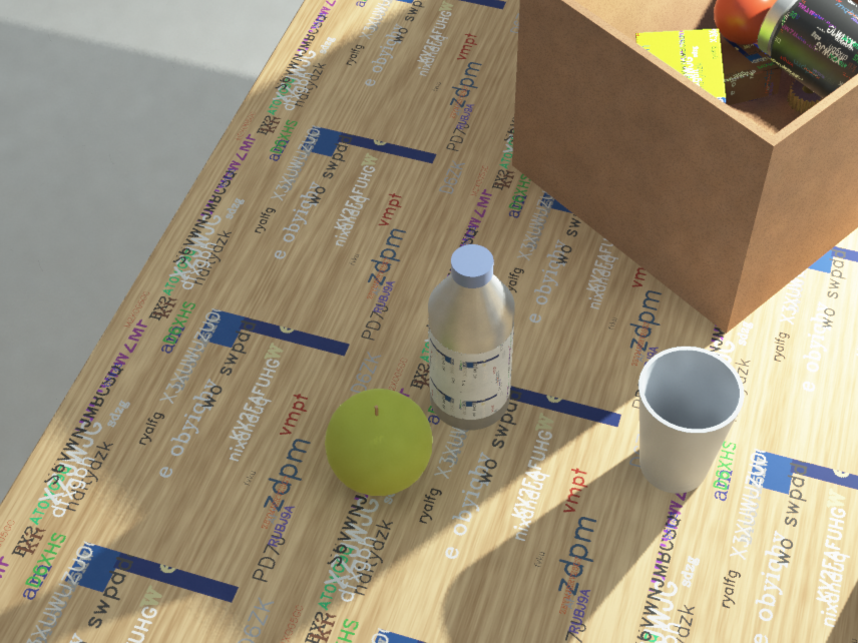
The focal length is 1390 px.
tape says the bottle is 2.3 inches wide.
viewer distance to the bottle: 37.6 inches.
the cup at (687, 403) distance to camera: 39.7 inches.
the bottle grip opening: 2.3 inches.
